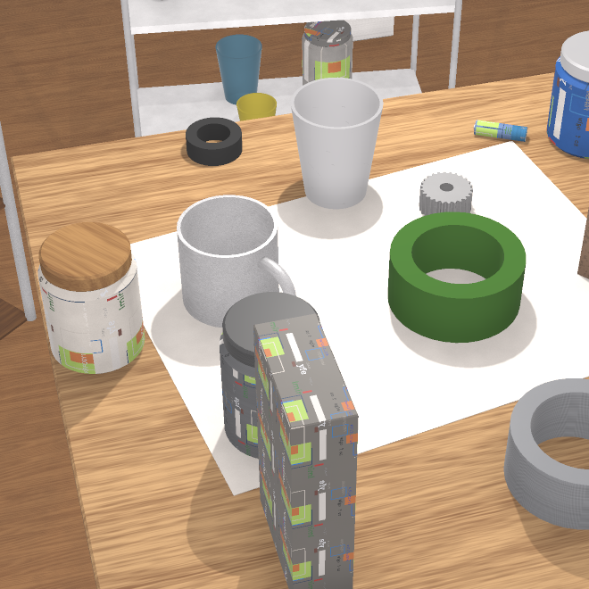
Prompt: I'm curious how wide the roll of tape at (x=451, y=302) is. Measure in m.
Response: 0.11 m.

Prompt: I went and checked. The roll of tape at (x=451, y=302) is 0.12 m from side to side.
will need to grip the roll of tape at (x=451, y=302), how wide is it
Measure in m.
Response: 0.12 m.

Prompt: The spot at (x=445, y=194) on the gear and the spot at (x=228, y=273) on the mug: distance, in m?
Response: 0.27 m.

